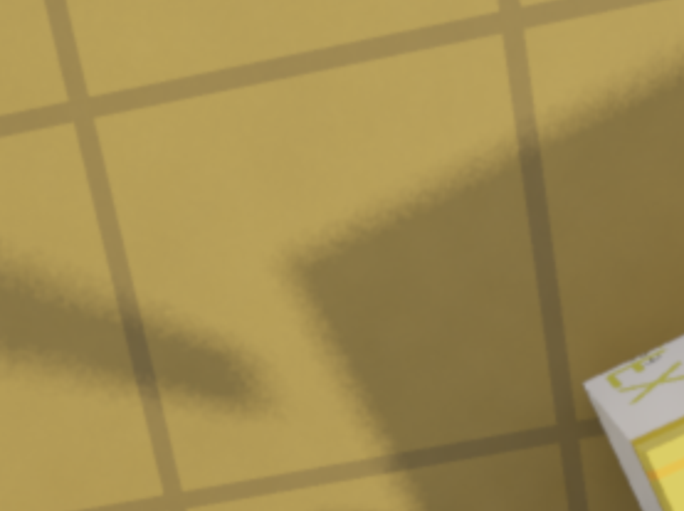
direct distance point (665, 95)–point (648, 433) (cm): 4.2
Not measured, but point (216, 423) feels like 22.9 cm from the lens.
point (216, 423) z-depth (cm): 15
